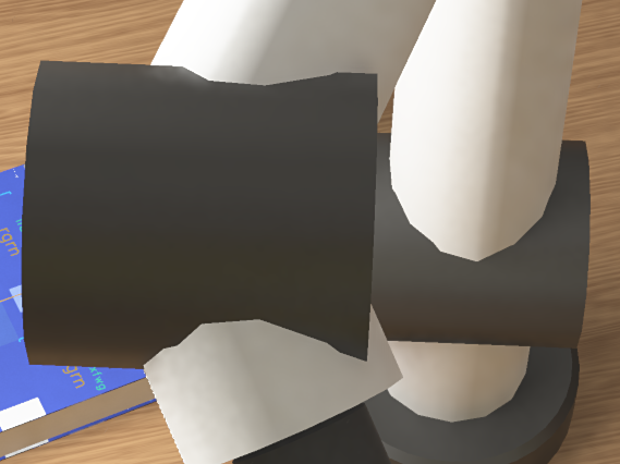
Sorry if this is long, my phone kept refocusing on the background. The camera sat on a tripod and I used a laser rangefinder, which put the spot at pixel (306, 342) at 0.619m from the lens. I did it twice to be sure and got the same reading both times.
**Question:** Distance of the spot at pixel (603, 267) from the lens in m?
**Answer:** It's 1.061m away.

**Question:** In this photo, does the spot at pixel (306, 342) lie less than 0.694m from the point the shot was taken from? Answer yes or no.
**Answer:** yes

